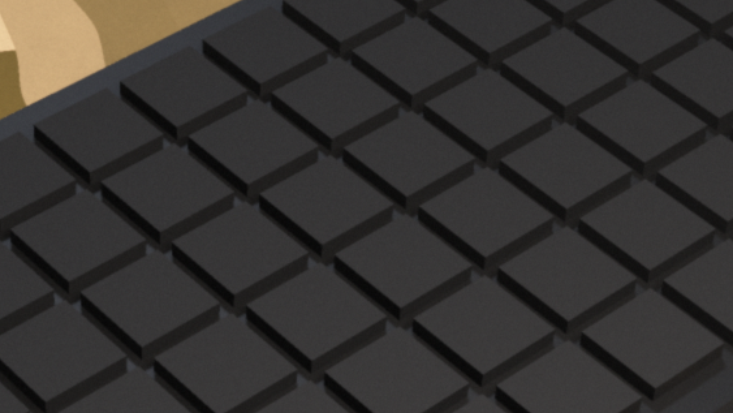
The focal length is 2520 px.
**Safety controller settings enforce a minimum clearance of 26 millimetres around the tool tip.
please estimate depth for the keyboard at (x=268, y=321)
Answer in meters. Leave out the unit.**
0.401

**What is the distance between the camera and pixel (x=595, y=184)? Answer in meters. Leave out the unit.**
0.431

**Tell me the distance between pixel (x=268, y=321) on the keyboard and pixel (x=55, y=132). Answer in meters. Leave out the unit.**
0.058

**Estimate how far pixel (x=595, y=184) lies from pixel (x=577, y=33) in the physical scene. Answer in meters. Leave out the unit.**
0.044

